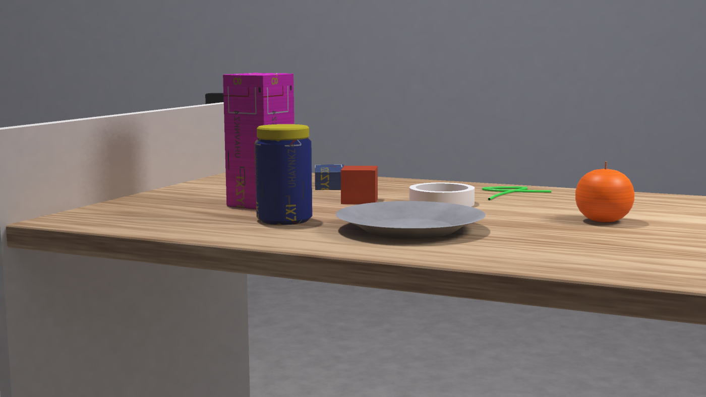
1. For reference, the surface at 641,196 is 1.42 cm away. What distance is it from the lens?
It looks closer to 1.42 m, so I'd double-check that 1.42 cm.
